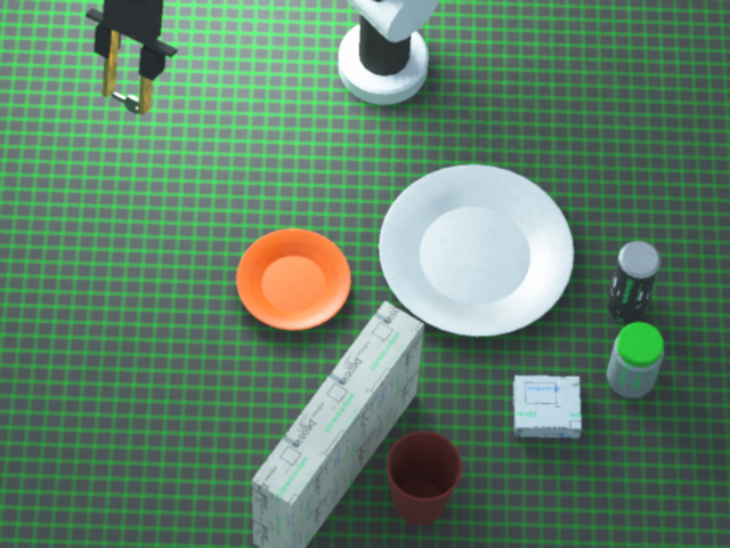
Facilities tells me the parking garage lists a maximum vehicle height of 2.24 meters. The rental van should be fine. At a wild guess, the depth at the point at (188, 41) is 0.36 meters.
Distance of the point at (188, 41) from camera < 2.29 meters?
no

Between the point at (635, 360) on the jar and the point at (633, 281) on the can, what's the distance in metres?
0.1

